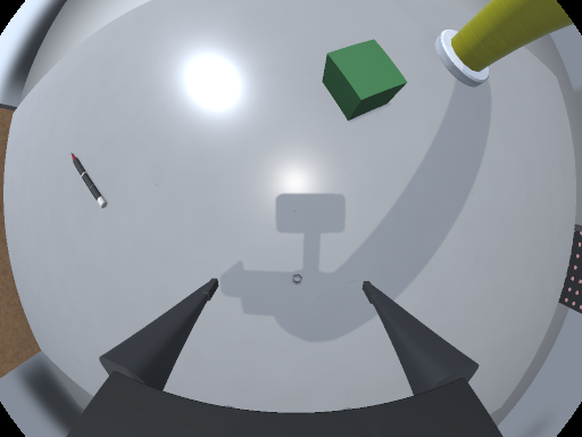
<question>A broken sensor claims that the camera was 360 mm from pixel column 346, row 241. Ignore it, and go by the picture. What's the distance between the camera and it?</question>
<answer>Approx. 208 mm</answer>
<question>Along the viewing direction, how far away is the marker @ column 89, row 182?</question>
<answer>Approx. 208 mm</answer>
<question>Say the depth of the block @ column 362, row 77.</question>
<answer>Approx. 142 mm</answer>
